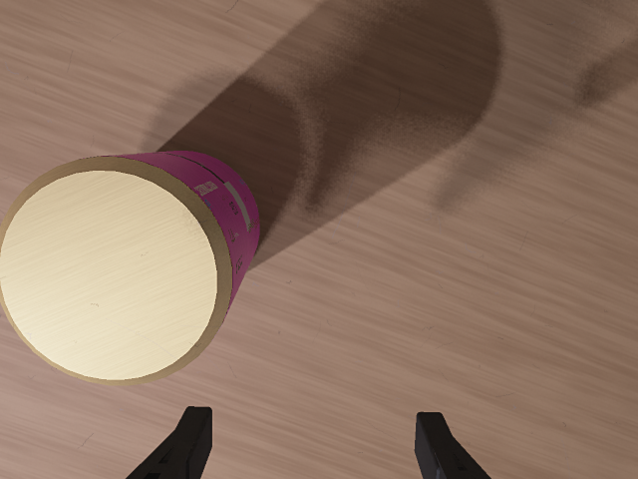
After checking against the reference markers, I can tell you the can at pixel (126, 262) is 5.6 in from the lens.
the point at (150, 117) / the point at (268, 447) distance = 6.5 in
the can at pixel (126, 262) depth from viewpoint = 5.6 in
